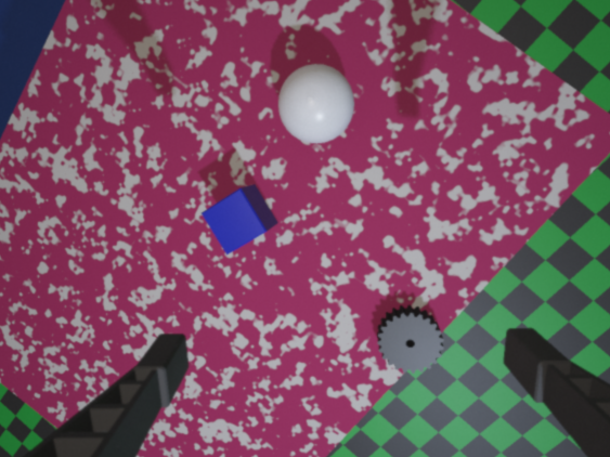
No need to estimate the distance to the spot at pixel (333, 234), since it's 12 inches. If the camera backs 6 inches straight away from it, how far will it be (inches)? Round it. 18 inches.
